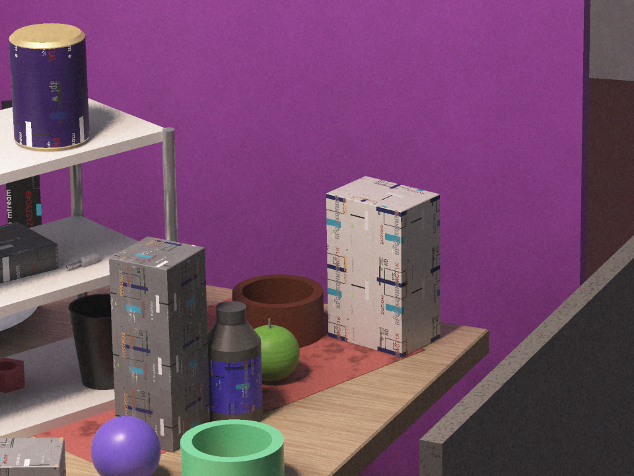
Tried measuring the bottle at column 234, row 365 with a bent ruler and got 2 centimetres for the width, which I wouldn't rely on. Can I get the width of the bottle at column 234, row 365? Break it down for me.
Depth ≈ 306.4 cm
Opposite edges: (209, 362), (261, 360)
Size in pixels = sqrt((261 - 209)^2 + (362 - 360)^2) = 52 px
Focal length ≈ 3110 px
True size = depth * size in pixels / focal length = 306.4 * 52 / 3110 = 5.1 cm
